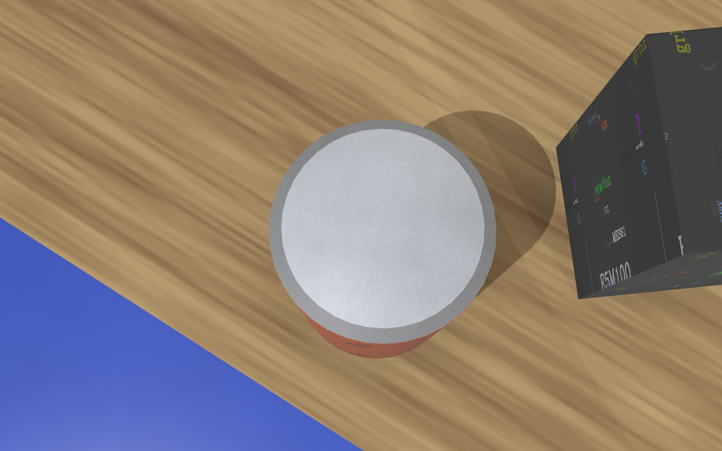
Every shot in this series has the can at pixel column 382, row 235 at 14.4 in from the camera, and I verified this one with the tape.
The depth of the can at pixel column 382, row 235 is 14.4 in.
